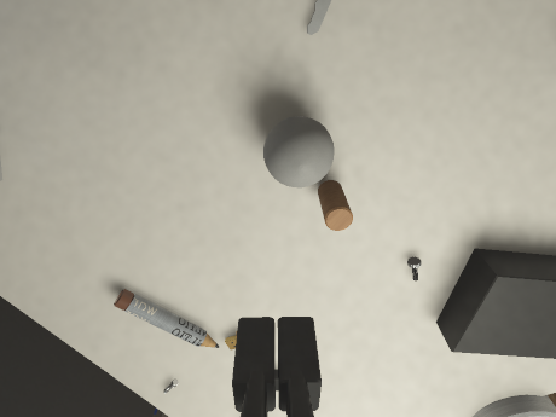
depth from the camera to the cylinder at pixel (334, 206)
About 19.6 cm.

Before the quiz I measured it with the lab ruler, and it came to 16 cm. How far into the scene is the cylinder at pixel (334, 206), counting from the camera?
16 cm.

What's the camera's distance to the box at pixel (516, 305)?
About 19.9 cm.

